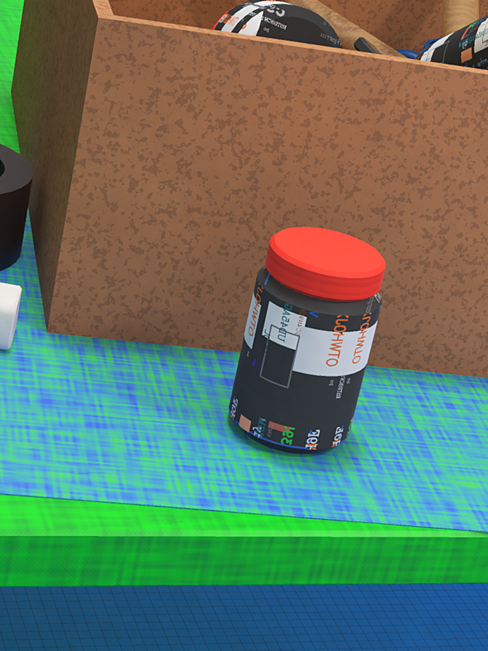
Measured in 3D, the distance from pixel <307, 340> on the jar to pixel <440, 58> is 28.5 cm.
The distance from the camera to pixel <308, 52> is 85.6 cm.
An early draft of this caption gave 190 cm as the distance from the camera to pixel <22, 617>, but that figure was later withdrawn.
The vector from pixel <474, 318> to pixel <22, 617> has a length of 126.3 cm.
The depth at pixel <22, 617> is 208.4 cm.
